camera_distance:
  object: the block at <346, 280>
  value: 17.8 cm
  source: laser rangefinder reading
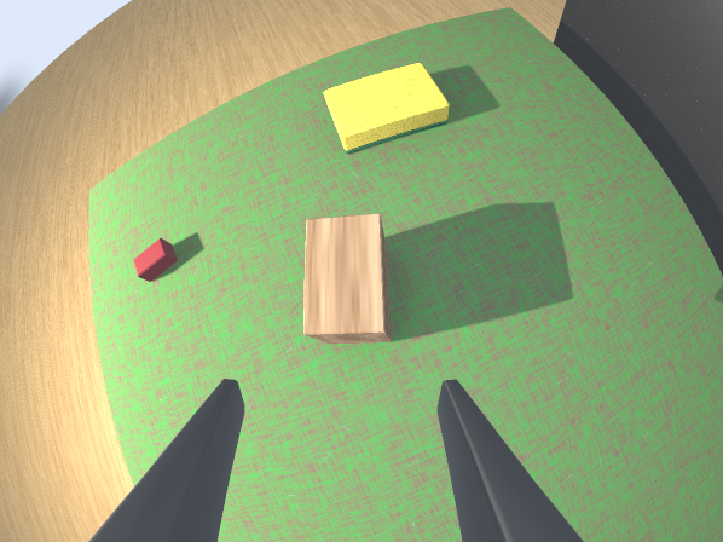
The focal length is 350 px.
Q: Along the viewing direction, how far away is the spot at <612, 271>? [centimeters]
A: Approx. 21.5 cm.
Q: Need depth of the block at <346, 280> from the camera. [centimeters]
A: 17.8 cm.
